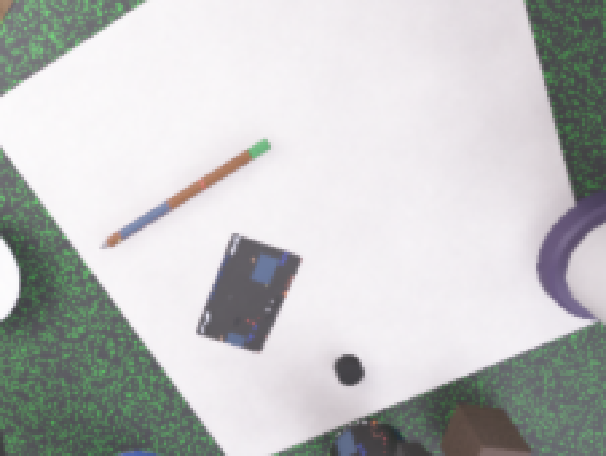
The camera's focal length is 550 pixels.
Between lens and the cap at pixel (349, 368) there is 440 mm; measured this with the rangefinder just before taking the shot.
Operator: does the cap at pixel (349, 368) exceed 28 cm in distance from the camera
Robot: yes
